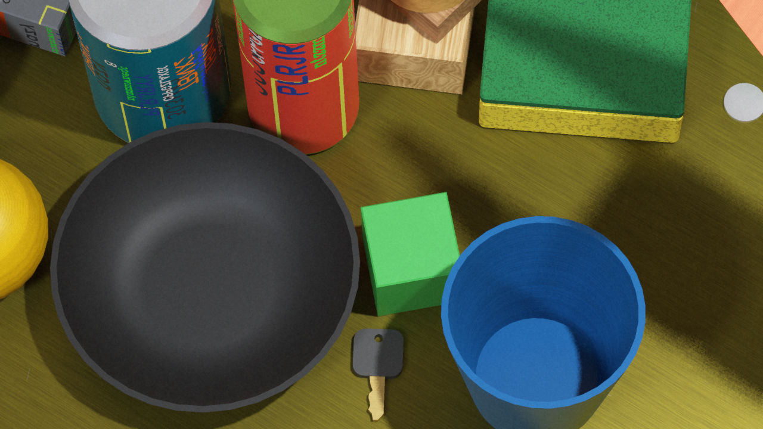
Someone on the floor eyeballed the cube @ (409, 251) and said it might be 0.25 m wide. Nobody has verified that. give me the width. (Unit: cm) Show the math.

Distance: about 141.6 cm
Edge pixels: (367, 262), (457, 245)
Apparent size = sqrt((457 - 367)^2 + (262 - 245)^2) = 92 px
Focal length: about 3120 px
Actual size = distance * apparent size / focal length = 141.6 * 92 / 3120 = 4.2 cm
